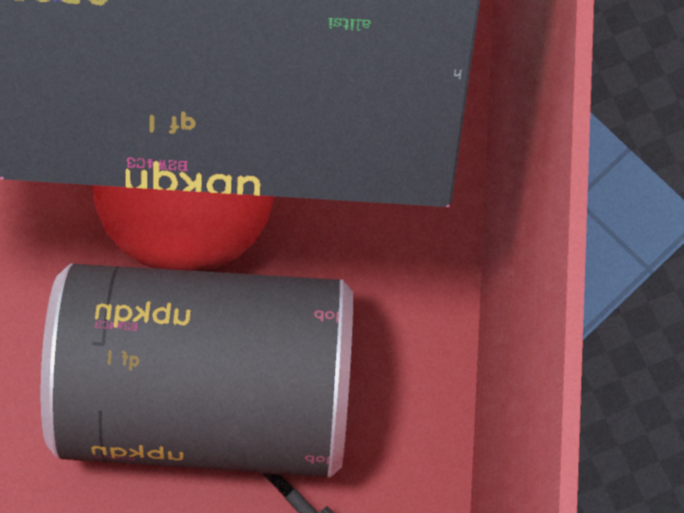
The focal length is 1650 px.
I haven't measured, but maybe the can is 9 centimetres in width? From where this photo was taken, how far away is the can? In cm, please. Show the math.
Real size ≈ 7.2 cm
Edges: (189, 467), (202, 271)
Apparent size = √((202 - 189)² + (467 - 271)²) = 196 px
Distance = focal length × real size / apparent size = 1650 × 7.2 / 196 = 60.6 cm
